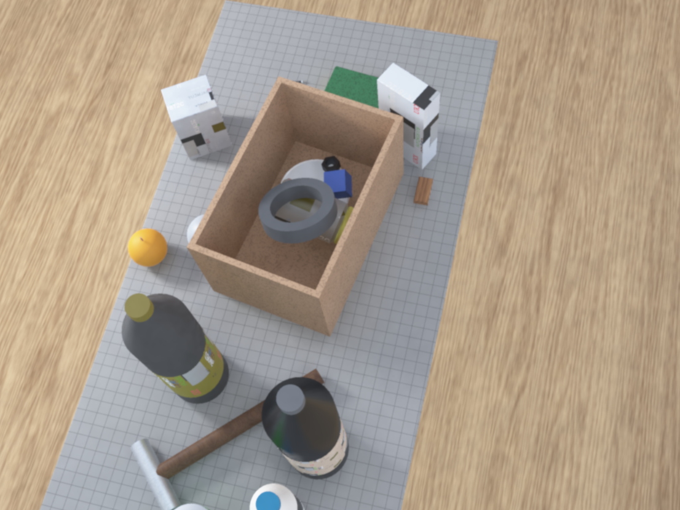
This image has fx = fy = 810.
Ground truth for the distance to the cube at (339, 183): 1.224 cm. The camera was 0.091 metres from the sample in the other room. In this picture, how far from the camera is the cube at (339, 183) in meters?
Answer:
It looks closer to 1.224 metres, so I'd double-check that 1.224 cm.
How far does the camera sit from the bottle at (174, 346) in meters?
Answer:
~0.99 metres.
